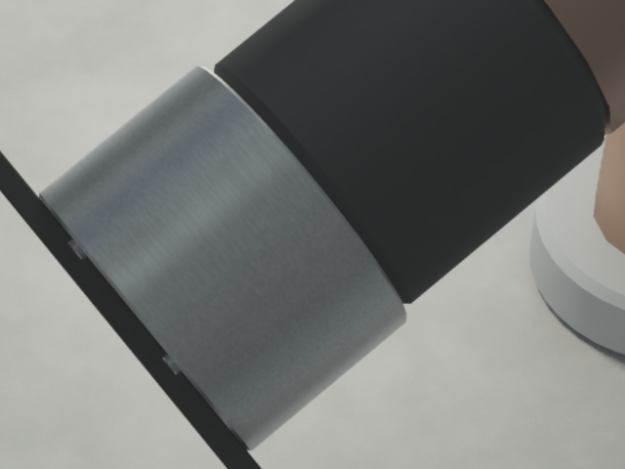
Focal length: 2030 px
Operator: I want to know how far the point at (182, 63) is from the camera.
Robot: 1.015 metres
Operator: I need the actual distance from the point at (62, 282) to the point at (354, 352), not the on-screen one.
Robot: 0.47 metres
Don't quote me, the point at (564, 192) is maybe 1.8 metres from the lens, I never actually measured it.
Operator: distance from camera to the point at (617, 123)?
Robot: 0.469 metres
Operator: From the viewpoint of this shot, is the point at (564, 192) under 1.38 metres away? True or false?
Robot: True
